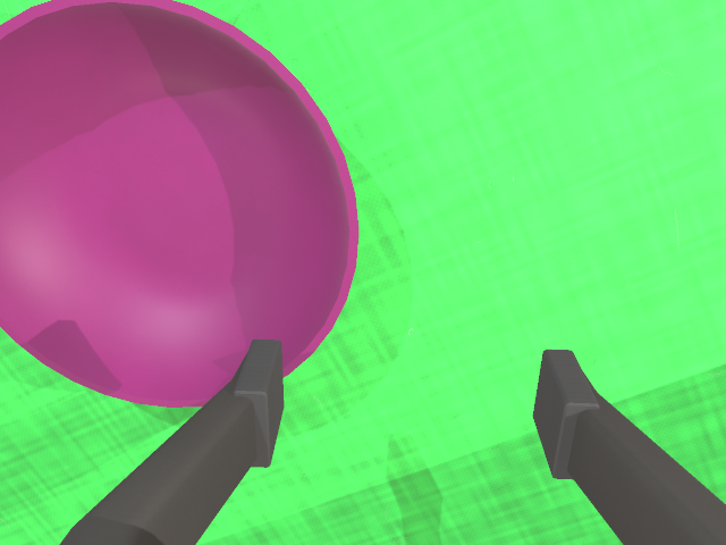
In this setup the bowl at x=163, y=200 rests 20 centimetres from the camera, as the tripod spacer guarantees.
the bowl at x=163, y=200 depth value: 20 centimetres
